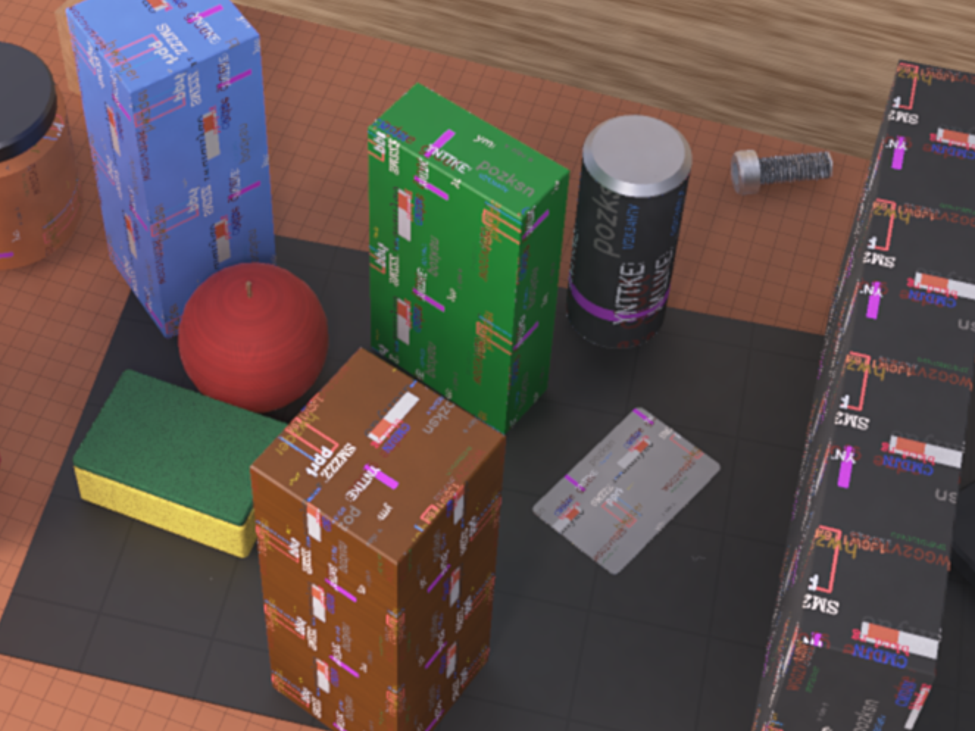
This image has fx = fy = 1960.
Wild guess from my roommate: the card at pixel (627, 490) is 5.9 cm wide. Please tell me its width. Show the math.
Depth ≈ 99.0 cm
Edges: (589, 452), (664, 525)
Apparent size = sqrt((664 - 589)^2 + (525 - 452)^2) = 105 px
True size = depth * apparent size / focal length = 99.0 * 105 / 1960 = 5.3 cm
